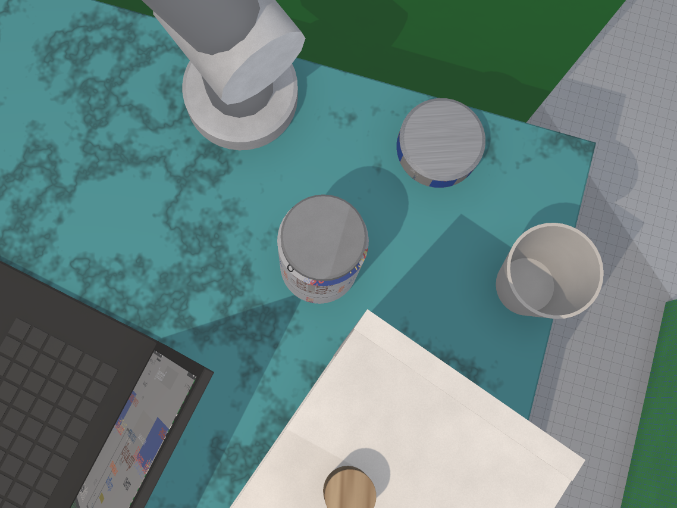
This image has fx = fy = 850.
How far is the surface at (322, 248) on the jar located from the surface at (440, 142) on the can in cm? Around 21 centimetres
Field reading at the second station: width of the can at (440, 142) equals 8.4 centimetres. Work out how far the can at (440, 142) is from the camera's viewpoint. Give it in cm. Around 83.5 centimetres
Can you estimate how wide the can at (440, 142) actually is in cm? 8.4 centimetres
